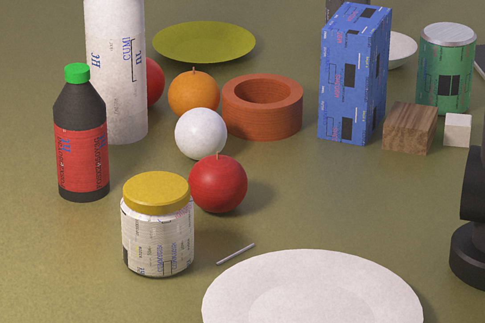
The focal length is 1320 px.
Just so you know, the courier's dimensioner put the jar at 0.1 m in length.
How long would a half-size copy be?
Going by the figure you gave, it's 0.05 m.
